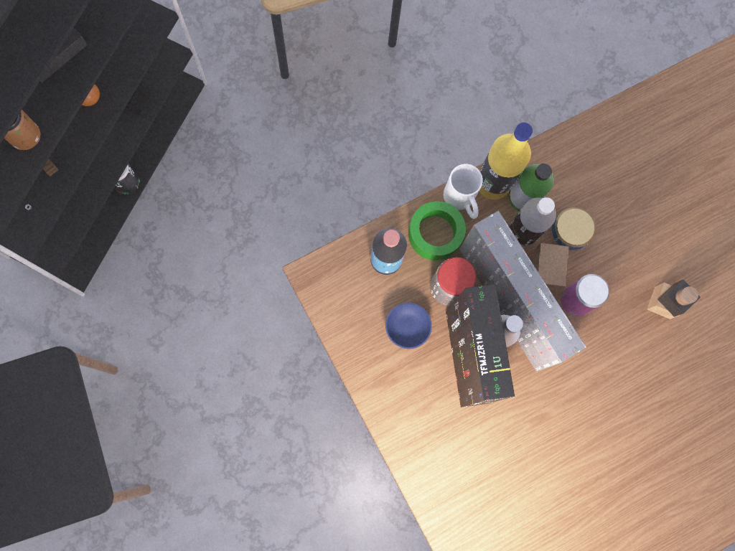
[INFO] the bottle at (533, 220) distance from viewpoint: 159 centimeters
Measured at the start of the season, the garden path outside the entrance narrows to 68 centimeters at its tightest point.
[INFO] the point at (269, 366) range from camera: 260 centimeters
